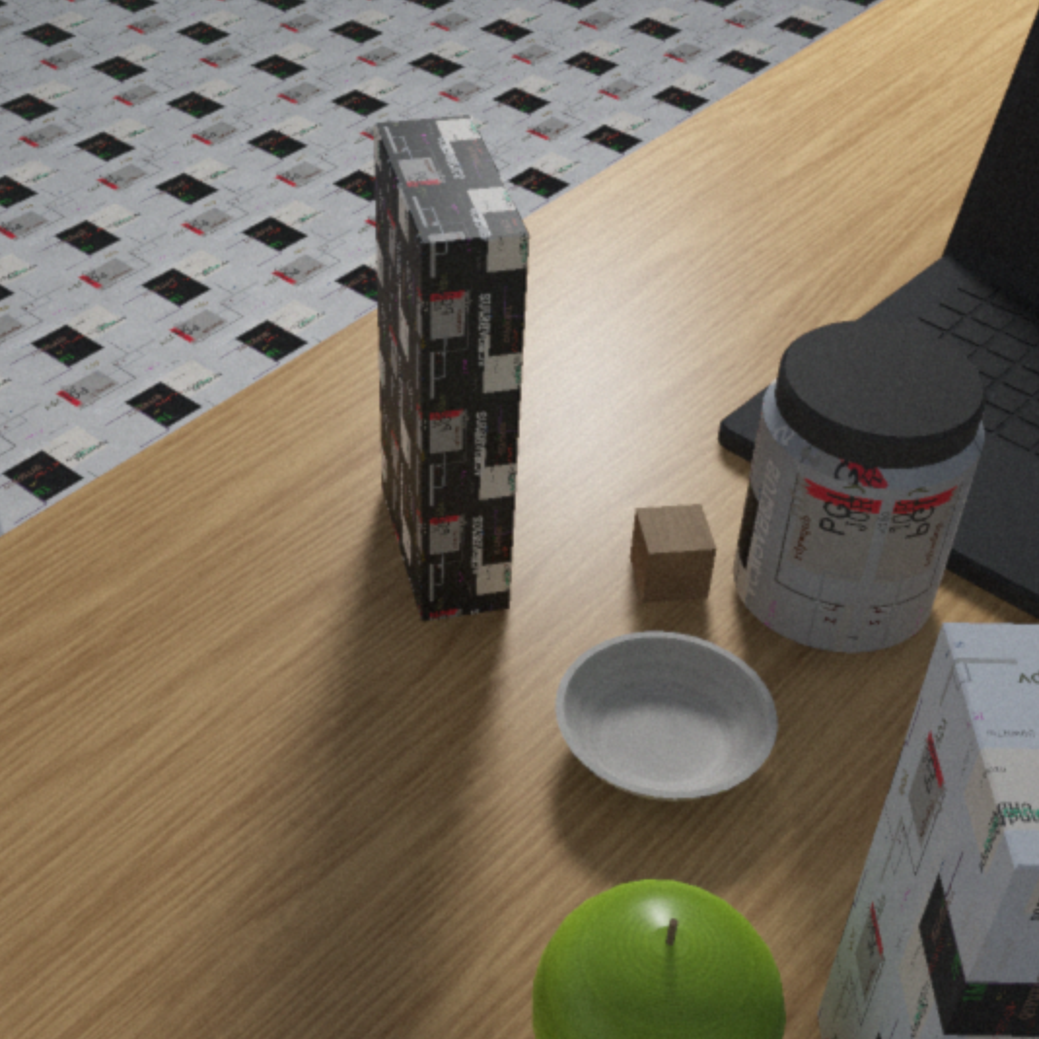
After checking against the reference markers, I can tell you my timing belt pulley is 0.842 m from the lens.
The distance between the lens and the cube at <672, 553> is 0.636 m.
